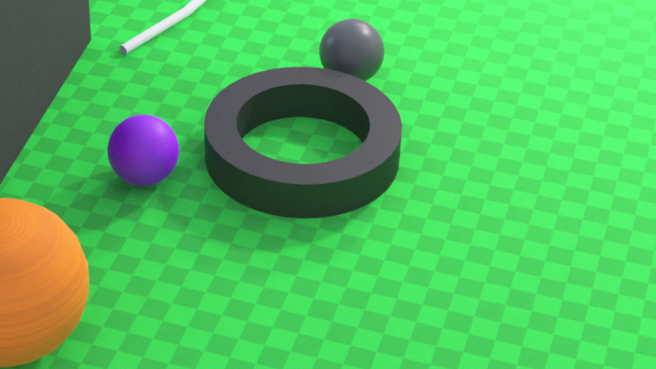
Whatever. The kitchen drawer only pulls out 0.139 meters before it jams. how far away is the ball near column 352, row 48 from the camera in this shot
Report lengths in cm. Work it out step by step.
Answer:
Real size ≈ 3.8 cm
Edge pixels: (322, 38), (383, 56)
Size in pixels = √((383 - 322)² + (56 - 38)²) = 64 px
Focal length ≈ 1570 px
Depth = focal length · real size / size in pixels = 1570 · 3.8 / 64 = 93.2 cm
